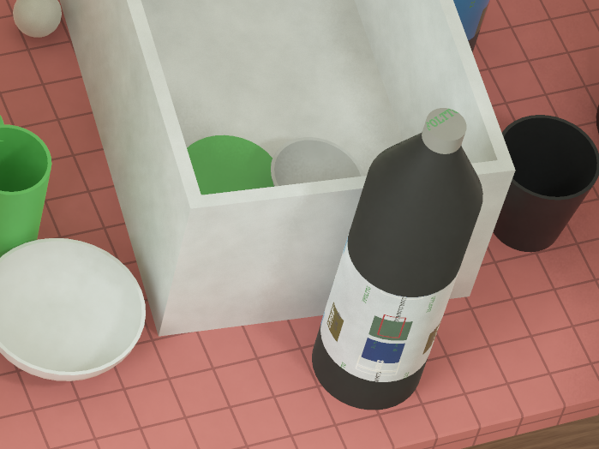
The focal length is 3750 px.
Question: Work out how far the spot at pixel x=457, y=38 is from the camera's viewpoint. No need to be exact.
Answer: 2.9m

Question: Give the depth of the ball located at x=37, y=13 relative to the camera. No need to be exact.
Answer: 3.1m

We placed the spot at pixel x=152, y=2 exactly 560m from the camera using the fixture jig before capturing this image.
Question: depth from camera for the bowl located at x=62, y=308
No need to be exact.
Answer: 2.9m

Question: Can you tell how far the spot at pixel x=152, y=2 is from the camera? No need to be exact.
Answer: That 560m doesn't fit this picture. I'd estimate 3.1m.

